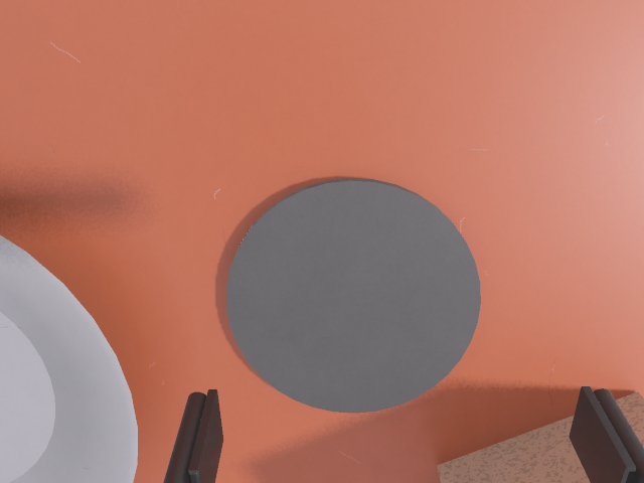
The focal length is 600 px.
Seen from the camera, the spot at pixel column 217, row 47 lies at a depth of 17.8 cm.
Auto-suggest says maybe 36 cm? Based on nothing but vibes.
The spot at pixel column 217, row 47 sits 17.8 cm from the camera.
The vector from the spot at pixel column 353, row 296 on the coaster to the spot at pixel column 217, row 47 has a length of 8.9 cm.
